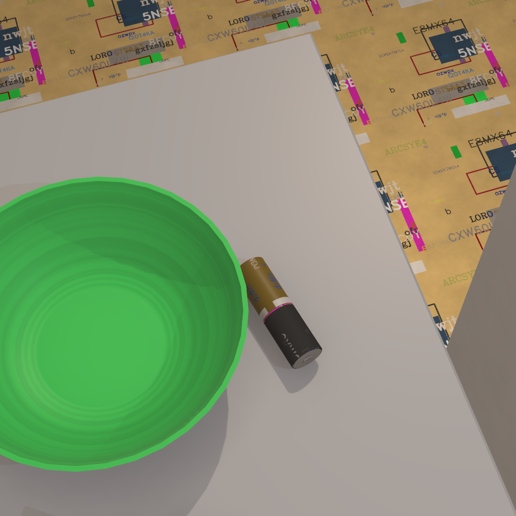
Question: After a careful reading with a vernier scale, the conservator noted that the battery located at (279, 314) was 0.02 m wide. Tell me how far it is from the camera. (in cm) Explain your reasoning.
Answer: Actual size = 2.0 cm (given)
Opposite edges: (263, 321), (291, 303)
Size in pixels = √((291 − 263)² + (321 − 303)²) = 33 px
Focal length ≈ 1020 px
Depth = focal length × actual size / size in pixels = 1020 × 2.0 / 33 = 61.8 cm
